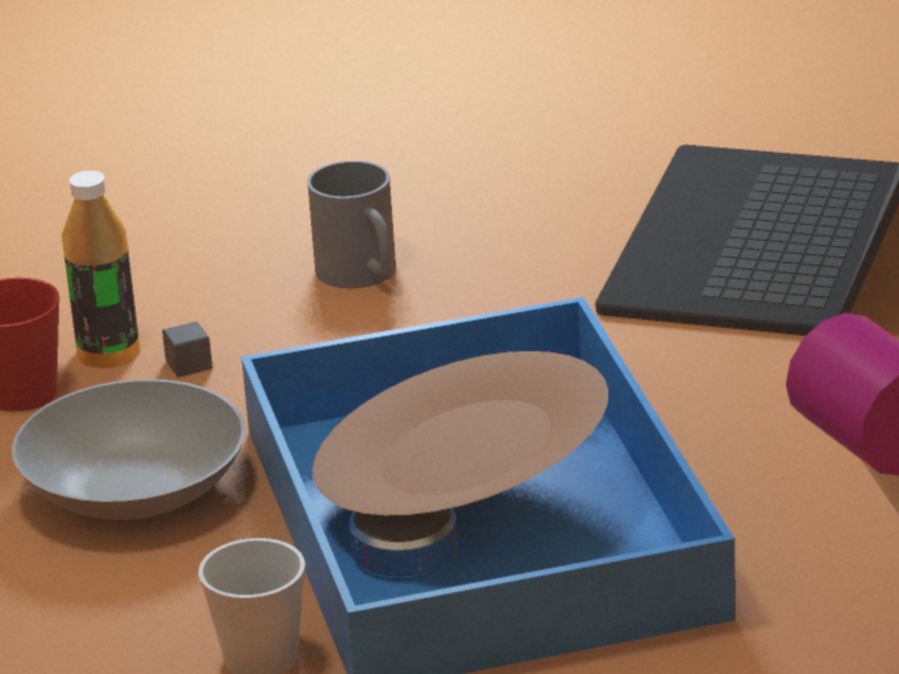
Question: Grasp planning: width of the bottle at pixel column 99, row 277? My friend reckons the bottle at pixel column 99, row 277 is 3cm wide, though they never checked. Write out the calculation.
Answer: Distance from the camera ~ 284.1 cm
Edges: (66, 273), (130, 265)
Apparent span = sqrt((130 - 66)**2 + (273 - 265)**2) = 64 px
Focal length ~ 3250 px
Actual span = distance from the camera * apparent span / focal length = 284.1 * 64 / 3250 = 5.6 cm
